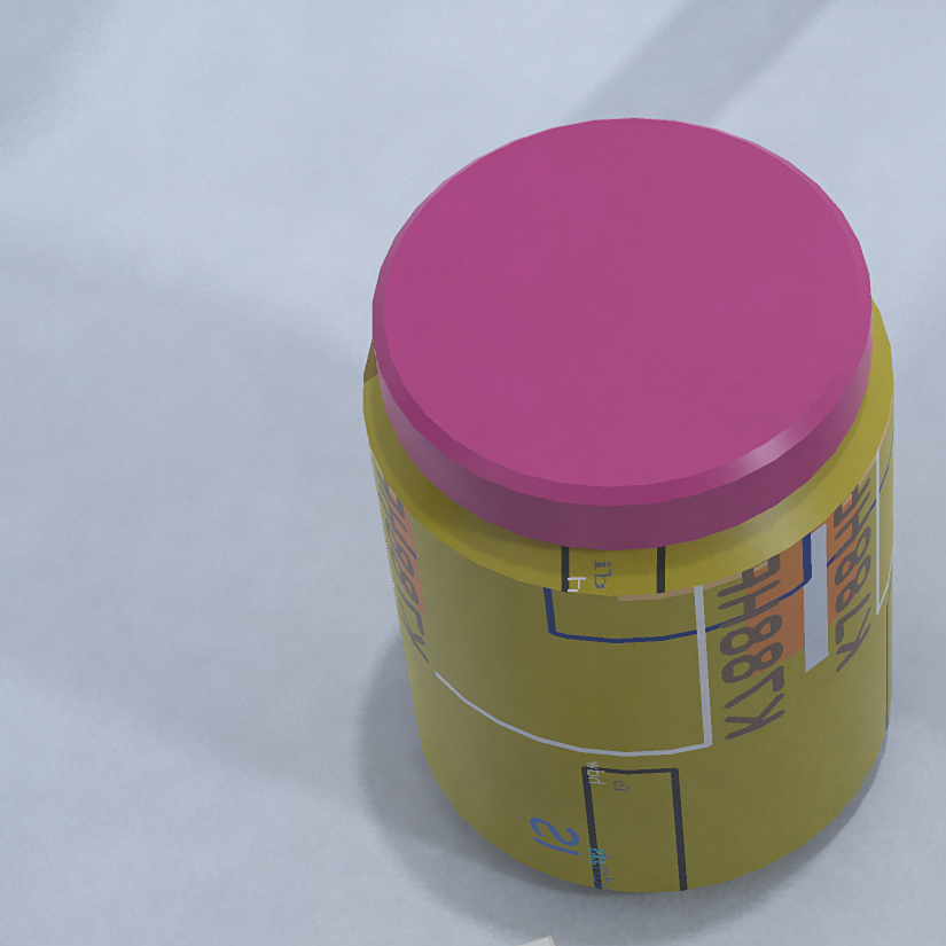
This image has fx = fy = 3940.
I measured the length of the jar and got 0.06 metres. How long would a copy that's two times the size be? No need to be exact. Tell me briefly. Going by the figure you gave, it's 0.12 metres.
